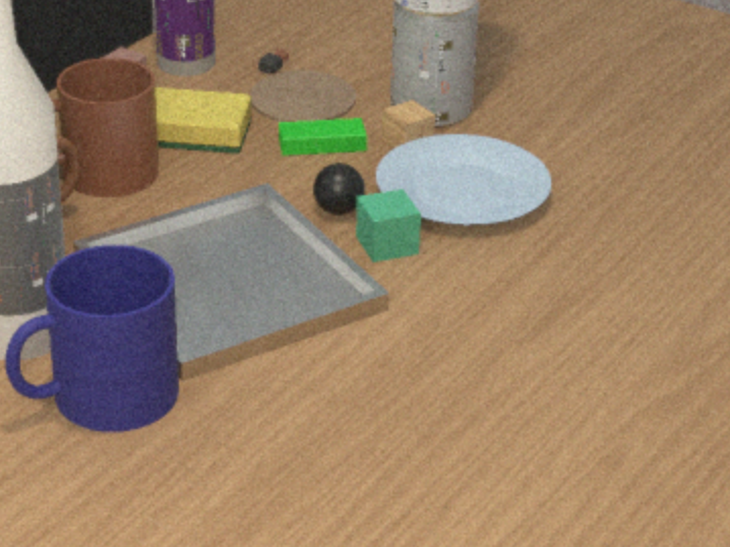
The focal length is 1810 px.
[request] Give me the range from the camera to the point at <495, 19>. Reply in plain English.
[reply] The range from the camera to the point at <495, 19> is 1.798 metres.
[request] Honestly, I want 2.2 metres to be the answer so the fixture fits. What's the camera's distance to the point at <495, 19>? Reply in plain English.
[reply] The distance from the camera to the point at <495, 19> is 1.798 metres.
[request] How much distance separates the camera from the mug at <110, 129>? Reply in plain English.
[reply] Seen from the camera, the mug at <110, 129> lies at a depth of 1.467 metres.
